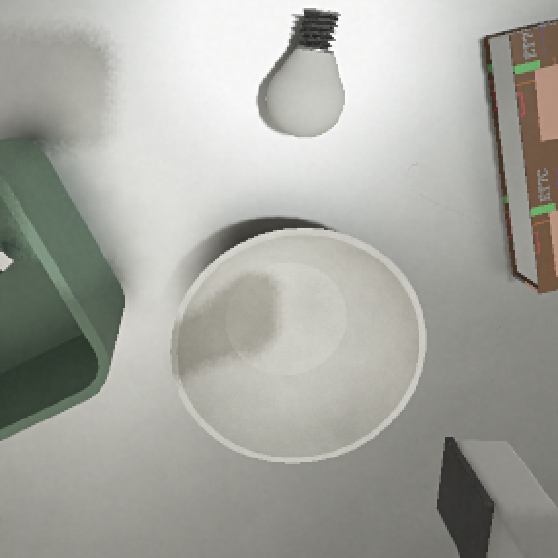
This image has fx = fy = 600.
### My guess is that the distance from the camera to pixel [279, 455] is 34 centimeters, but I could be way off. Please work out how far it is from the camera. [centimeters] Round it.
30 centimeters

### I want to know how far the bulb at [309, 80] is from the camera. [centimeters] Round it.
24 centimeters

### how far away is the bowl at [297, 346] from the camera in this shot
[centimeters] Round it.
32 centimeters

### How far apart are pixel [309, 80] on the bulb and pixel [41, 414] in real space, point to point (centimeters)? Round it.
17 centimeters

